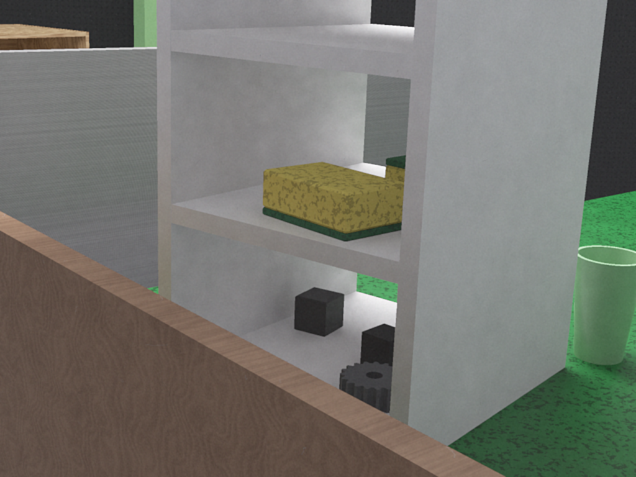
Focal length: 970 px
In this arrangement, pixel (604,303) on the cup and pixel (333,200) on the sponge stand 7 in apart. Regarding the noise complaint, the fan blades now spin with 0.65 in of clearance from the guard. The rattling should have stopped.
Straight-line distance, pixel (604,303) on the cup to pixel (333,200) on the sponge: 7 in.
